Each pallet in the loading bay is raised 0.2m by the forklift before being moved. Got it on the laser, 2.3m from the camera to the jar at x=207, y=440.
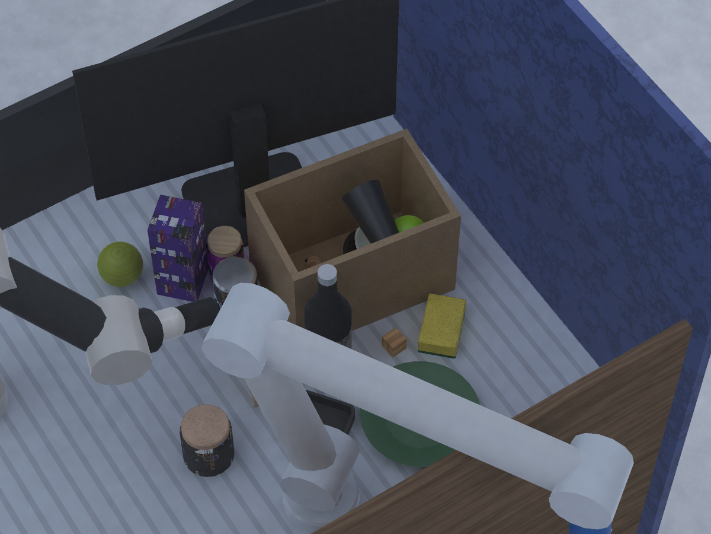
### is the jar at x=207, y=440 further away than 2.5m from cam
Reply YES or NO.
NO

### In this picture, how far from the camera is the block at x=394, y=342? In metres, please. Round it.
2.4m

